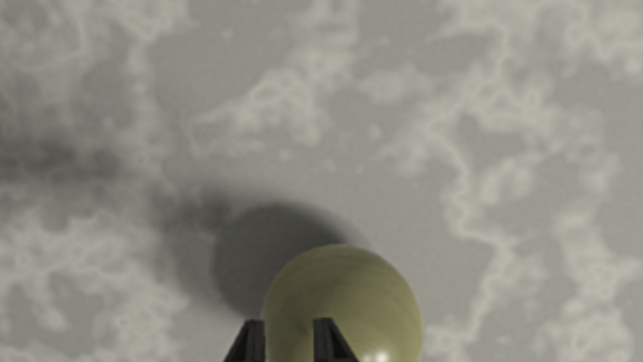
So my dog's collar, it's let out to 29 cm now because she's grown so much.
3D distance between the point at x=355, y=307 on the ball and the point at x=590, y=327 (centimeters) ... 11
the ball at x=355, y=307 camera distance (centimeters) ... 16.5
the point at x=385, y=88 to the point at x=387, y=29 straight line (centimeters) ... 2
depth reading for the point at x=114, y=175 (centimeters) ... 19.4
